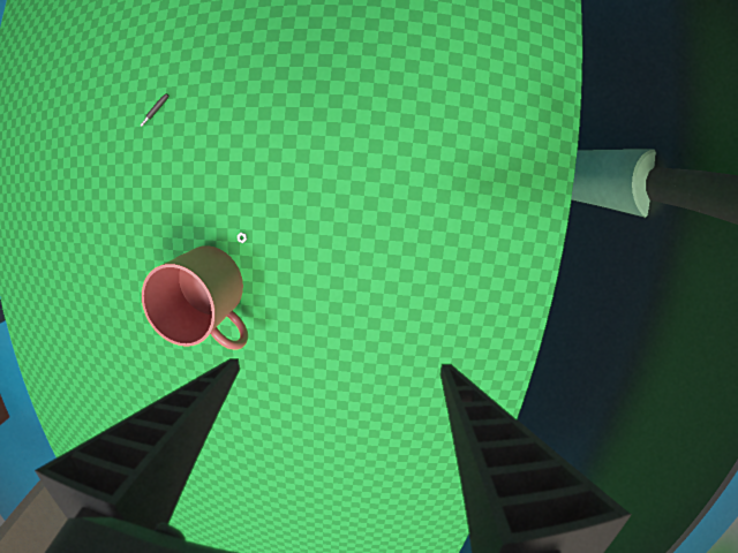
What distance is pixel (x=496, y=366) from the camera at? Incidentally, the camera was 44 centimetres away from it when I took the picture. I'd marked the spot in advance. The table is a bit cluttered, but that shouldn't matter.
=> 44 centimetres, as you mentioned.
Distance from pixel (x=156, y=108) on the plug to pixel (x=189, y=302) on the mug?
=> 24 centimetres
